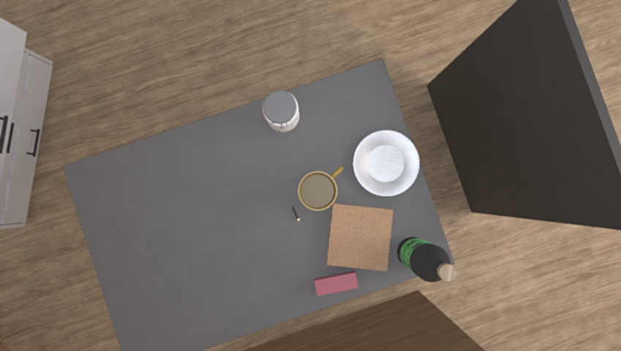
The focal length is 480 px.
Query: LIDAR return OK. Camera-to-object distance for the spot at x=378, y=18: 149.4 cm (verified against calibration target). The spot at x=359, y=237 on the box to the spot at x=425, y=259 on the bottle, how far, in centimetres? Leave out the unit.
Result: 16.8
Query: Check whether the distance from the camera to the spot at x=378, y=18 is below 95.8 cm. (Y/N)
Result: N
